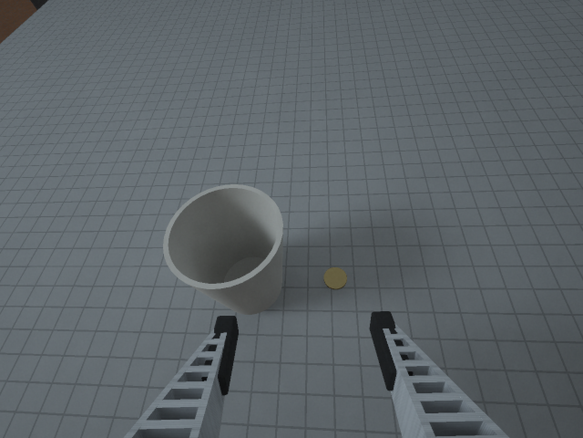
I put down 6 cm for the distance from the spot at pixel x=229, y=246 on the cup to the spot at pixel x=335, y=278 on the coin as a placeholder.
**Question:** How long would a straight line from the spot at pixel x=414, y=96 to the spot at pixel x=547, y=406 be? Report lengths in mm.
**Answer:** approximately 306 millimetres

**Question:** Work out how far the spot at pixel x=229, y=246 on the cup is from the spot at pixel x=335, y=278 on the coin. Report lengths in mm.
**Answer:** approximately 86 millimetres

